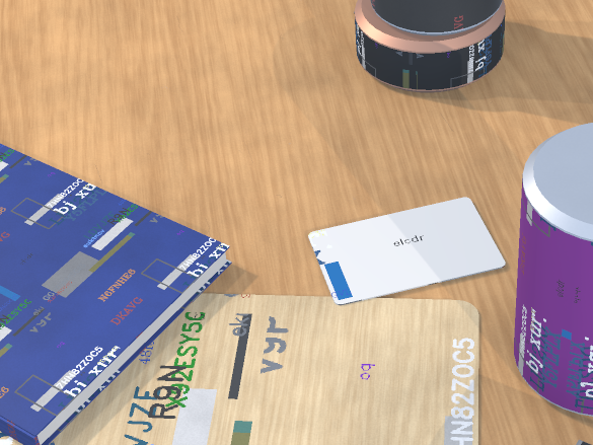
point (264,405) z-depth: 61.6cm.
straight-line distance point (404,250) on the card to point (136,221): 13.7cm.
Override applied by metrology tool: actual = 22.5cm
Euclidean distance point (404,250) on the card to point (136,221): 22.5cm.
